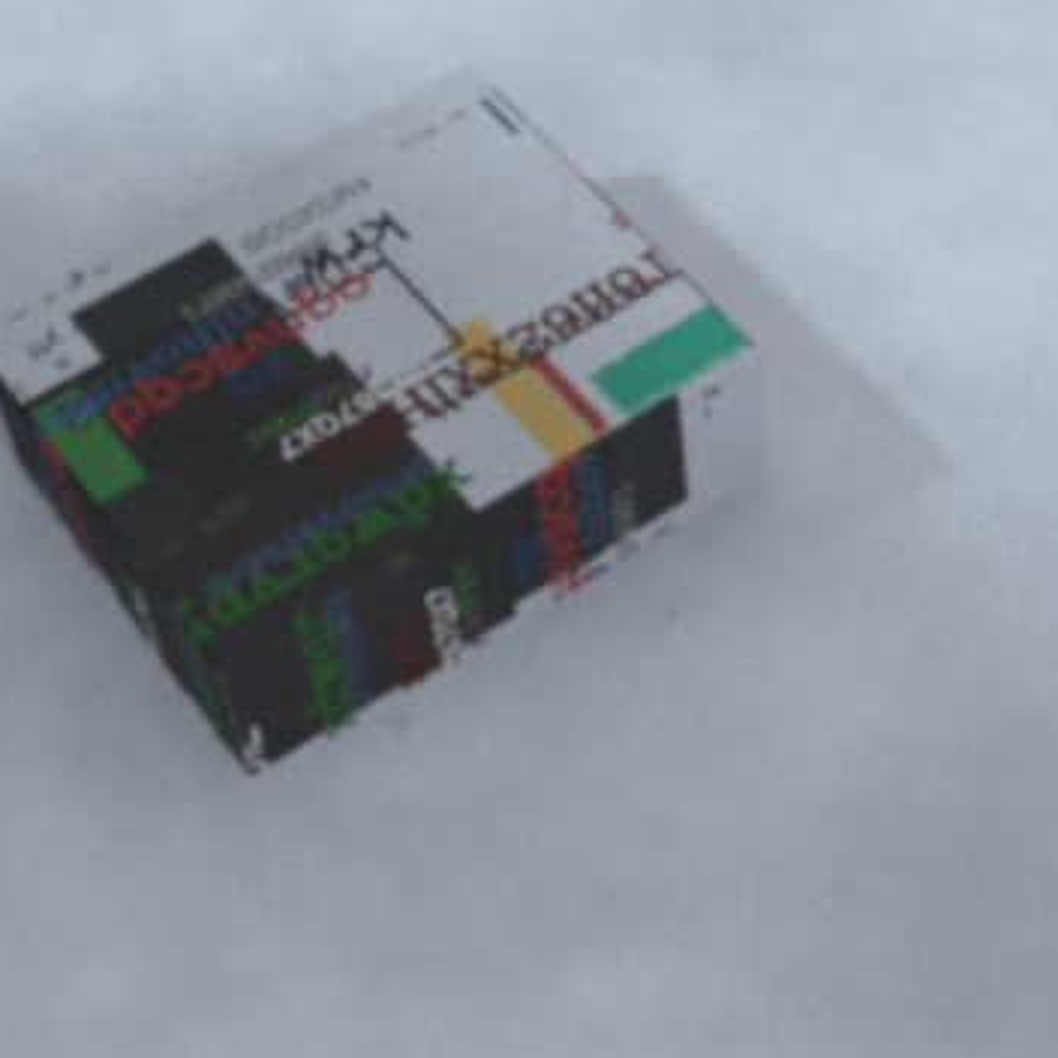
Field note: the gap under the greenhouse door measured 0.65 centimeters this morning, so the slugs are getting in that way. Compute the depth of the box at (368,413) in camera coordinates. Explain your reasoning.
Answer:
Actual size ~ 8.8 cm
Edges: (90, 570), (639, 234)
Size in pixels = sqrt((639 - 90)**2 + (570 - 234)**2) = 644 px
Focal length ~ 2980 px
Distance from the camera = focal length * actual size / size in pixels = 2980 * 8.8 / 644 = 40.7 cm
